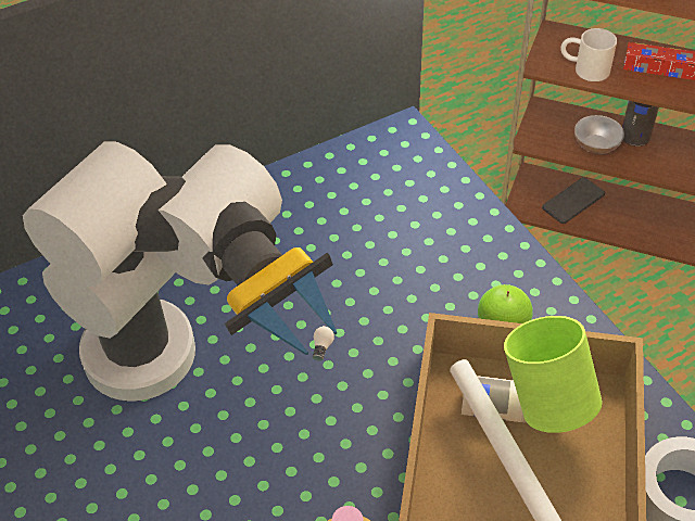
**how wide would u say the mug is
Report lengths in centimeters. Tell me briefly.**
8.7 centimeters, roughly.

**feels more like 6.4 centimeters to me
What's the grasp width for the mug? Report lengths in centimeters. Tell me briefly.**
8.7 centimeters

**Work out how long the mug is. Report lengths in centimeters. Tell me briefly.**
13.1 centimeters.

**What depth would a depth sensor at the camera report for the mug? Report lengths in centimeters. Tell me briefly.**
The depth is 112.6 centimeters.

